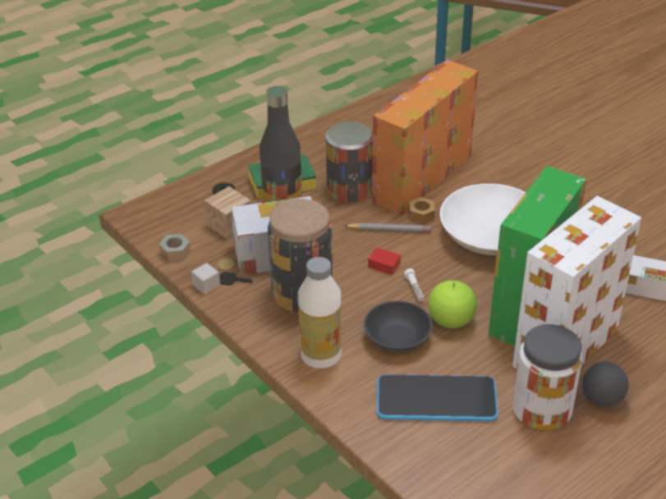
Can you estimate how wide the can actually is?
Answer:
0.07 m
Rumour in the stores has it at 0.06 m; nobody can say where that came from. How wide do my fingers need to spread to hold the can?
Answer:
0.07 m
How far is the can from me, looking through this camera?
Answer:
1.7 m
